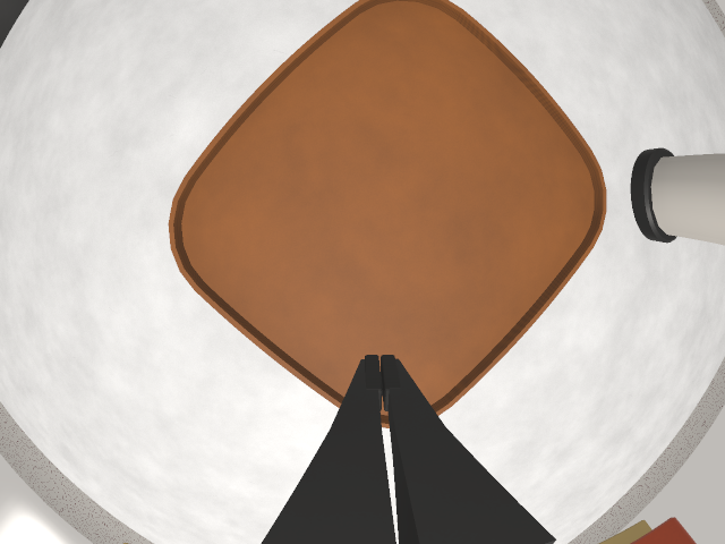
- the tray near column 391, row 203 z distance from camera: 19.1 centimetres
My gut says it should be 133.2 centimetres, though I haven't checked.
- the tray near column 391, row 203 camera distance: 19.1 centimetres
